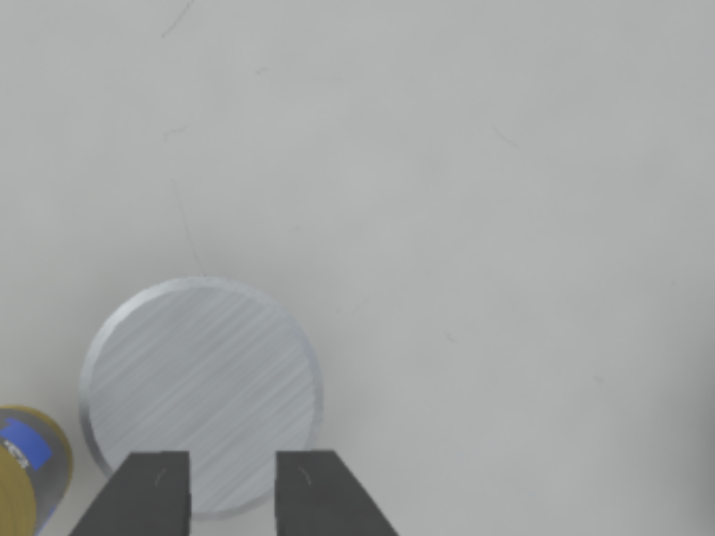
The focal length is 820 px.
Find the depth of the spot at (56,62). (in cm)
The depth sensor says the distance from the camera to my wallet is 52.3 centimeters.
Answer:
30.6 centimetres
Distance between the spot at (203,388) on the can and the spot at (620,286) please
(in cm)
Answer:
17.5 centimetres
